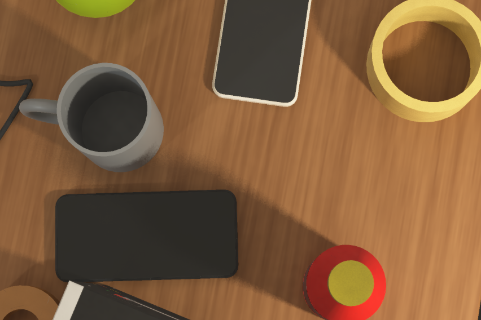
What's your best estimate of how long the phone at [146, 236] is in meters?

0.143 meters

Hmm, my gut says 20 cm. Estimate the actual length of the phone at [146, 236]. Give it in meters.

0.143 meters

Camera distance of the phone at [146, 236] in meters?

0.899 meters

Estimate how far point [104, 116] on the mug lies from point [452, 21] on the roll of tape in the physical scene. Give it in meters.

0.288 meters

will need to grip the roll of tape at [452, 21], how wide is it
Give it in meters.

0.099 meters

